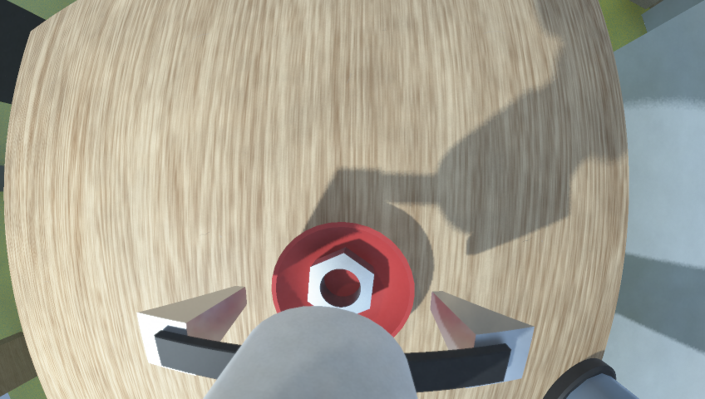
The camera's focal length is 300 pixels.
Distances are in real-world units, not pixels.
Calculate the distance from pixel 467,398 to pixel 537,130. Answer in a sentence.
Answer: As the crow flies, pixel 467,398 to pixel 537,130 is 223 mm.
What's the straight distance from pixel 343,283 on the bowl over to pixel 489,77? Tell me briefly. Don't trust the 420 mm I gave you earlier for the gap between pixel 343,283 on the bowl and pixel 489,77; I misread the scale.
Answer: Straight-line distance, pixel 343,283 on the bowl to pixel 489,77: 181 mm.
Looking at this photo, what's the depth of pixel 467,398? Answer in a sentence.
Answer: The scene depth at pixel 467,398 is 199 mm.
